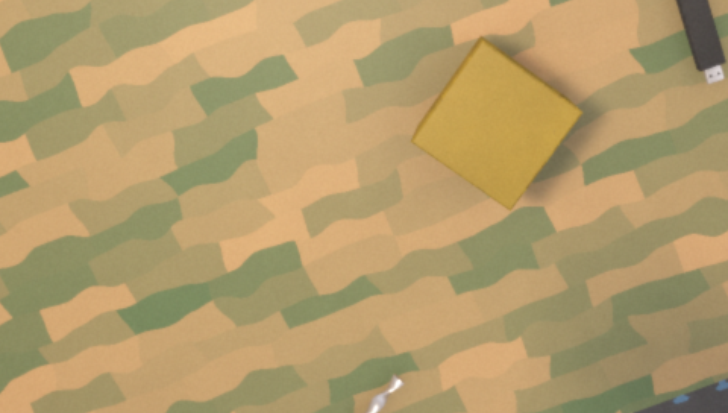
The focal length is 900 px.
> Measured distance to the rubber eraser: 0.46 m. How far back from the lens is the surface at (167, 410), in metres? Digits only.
0.459
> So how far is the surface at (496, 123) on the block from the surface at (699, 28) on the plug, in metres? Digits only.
0.107
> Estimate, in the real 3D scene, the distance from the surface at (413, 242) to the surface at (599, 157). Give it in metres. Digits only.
0.096
